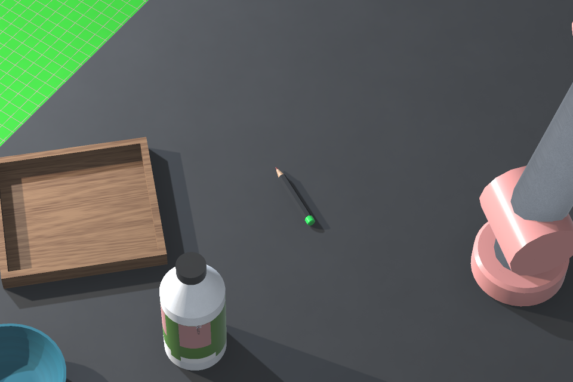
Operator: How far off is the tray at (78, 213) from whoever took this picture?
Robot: 1.76m
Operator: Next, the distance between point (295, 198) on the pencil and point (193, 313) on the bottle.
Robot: 0.26m
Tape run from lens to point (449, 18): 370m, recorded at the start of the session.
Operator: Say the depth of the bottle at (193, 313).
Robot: 1.57m
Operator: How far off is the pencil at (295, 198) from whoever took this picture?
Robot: 1.77m
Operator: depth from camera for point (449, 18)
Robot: About 1.94m, going by the photo. Is 370m a typo?
